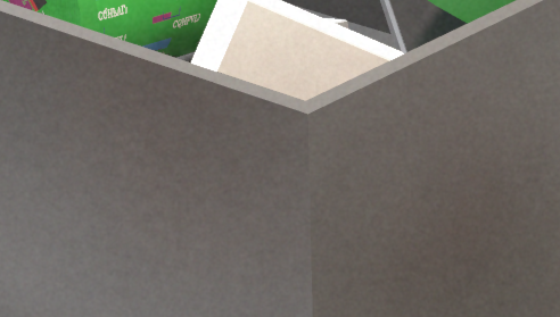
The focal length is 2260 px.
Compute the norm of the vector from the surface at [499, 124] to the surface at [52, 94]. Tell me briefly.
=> Close to 16.5 centimeters.
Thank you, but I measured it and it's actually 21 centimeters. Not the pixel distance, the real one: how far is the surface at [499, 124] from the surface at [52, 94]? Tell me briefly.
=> Straight line: 21 centimeters.
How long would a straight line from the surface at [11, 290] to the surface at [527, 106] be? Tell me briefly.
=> Straight line: 27.5 centimeters.
